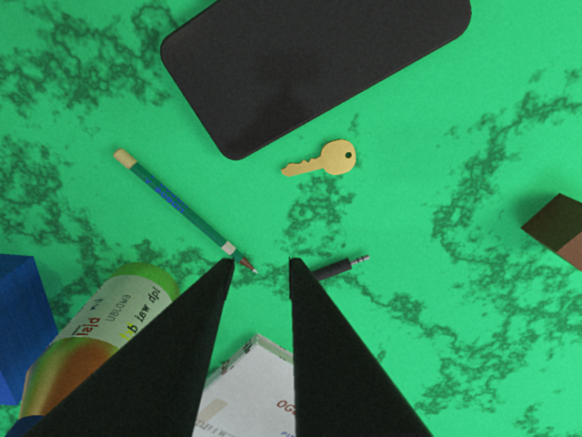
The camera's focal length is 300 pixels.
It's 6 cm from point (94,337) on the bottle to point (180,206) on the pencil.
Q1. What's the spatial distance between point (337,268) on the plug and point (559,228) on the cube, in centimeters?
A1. around 10 cm

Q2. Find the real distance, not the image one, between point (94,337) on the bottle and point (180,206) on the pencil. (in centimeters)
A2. 6 cm

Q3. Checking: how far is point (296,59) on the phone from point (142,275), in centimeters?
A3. around 12 cm

